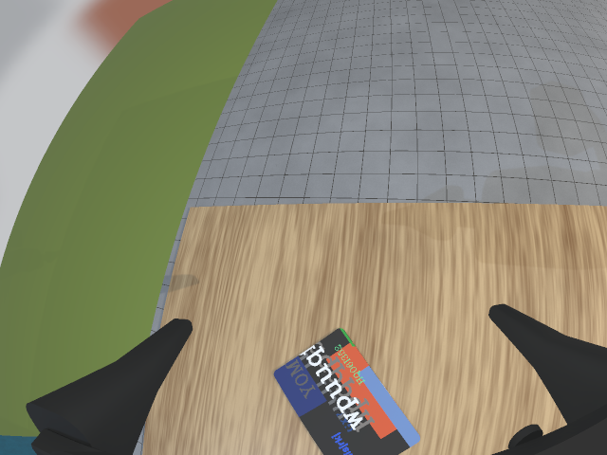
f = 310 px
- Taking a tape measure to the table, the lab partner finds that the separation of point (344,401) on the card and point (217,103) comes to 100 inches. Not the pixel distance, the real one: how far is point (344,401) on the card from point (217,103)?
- 100 inches
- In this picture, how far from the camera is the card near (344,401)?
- roughly 7.7 inches
